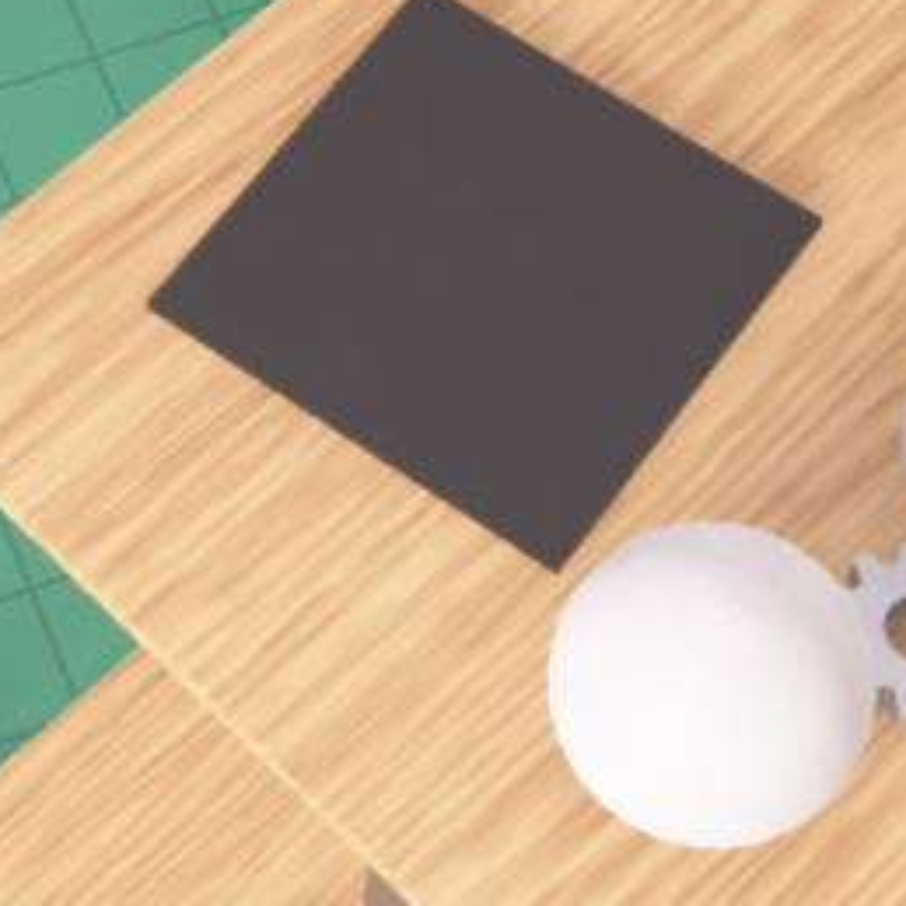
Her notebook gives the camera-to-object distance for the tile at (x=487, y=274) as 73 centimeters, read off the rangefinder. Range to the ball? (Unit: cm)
That's 62.7 cm.
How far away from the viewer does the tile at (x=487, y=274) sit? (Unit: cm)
73 cm from the camera.
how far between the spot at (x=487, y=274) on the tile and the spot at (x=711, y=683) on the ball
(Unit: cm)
It comes to 12.4 cm.
